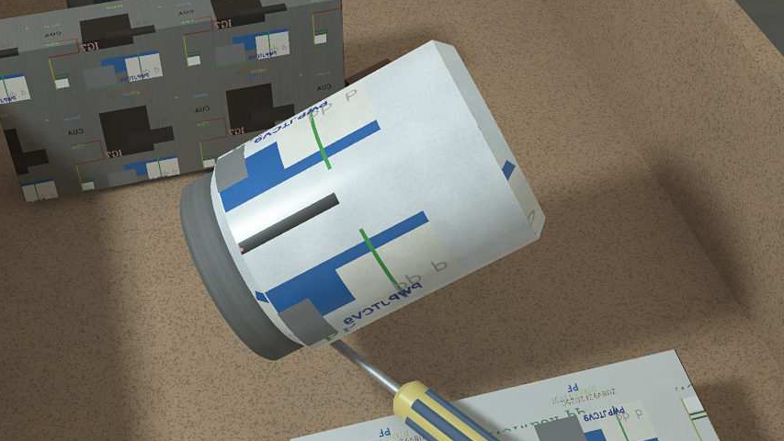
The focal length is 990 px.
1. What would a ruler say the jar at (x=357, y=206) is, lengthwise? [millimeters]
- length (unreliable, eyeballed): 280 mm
Along its longest axis, the jar at (x=357, y=206) measures 122 mm.
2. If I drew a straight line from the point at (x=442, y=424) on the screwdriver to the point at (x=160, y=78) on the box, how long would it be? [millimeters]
The distance from the point at (x=442, y=424) on the screwdriver to the point at (x=160, y=78) on the box is 238 mm.
